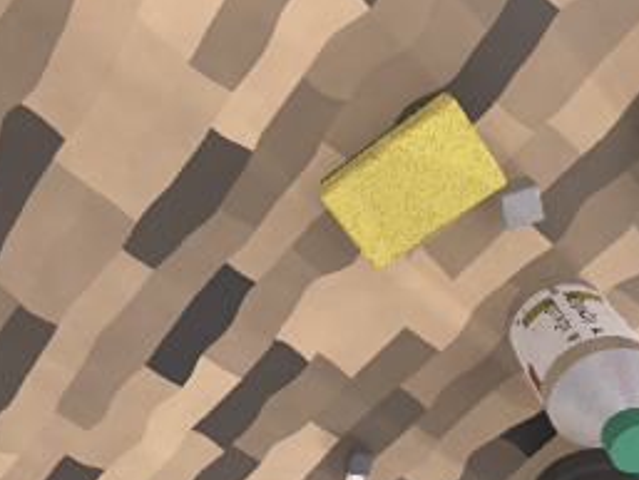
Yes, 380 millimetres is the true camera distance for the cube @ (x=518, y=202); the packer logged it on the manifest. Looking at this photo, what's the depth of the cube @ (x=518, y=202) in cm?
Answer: 38cm
